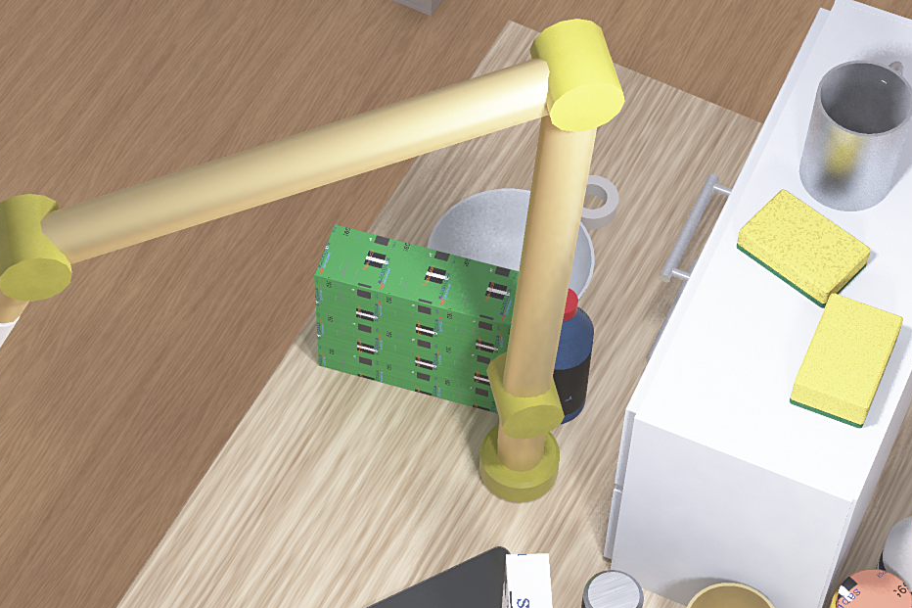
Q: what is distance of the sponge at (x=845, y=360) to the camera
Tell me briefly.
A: Depth: 204 cm.
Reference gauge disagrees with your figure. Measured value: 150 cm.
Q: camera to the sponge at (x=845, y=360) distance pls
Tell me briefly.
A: 150 cm from the camera.
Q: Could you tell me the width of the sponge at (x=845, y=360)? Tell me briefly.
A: 5 cm wide.
